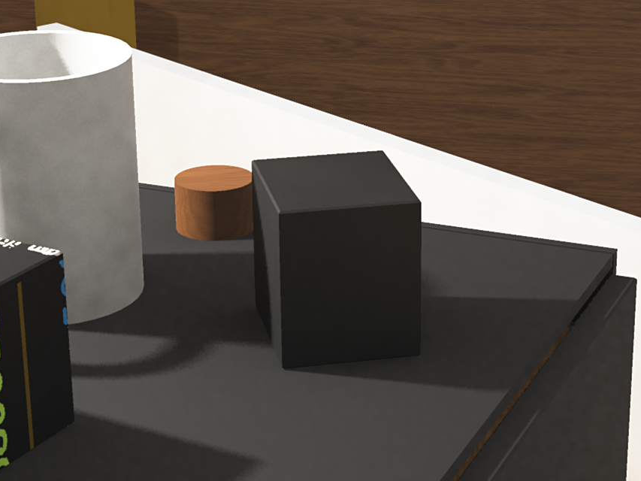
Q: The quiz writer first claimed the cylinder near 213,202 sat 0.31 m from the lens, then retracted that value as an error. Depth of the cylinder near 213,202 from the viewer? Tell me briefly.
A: About 0.802 m from the camera.
